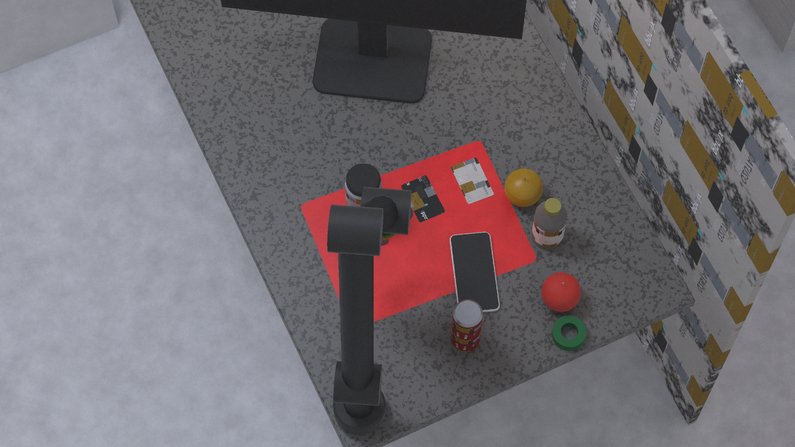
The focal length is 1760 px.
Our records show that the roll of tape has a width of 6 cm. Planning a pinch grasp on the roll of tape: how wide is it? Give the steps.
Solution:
Actual span = 6.0 cm, as given
So the width is 6.0 cm.
